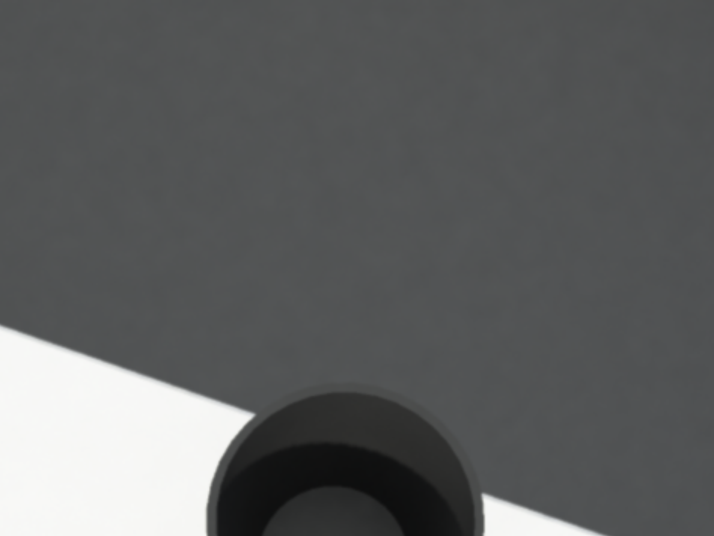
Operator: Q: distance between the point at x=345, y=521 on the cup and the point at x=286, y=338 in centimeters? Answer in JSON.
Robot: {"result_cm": 76}
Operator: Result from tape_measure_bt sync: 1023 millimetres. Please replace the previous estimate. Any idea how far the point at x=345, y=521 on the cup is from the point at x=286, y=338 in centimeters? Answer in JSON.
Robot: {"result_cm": 102.3}
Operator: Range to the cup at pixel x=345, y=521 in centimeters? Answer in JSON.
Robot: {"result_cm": 68.1}
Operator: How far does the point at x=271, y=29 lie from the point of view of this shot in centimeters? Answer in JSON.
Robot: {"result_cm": 184.6}
